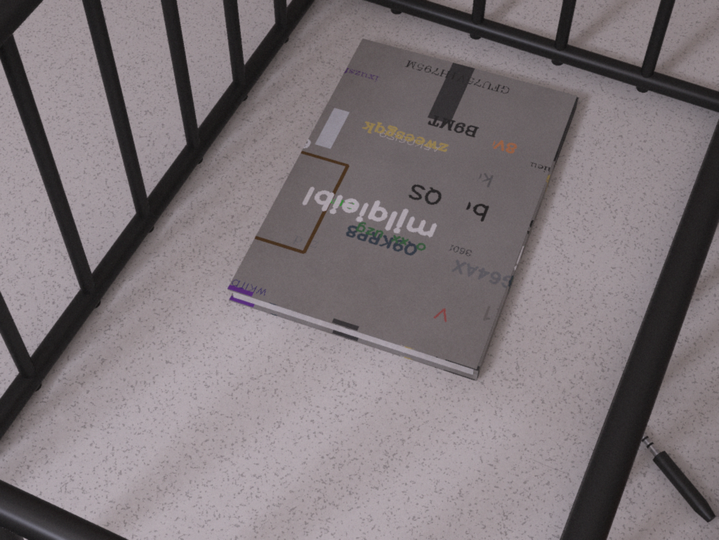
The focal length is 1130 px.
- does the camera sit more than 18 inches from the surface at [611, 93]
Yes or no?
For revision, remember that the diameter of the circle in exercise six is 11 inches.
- yes
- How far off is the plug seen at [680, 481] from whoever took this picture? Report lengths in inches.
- 19 inches
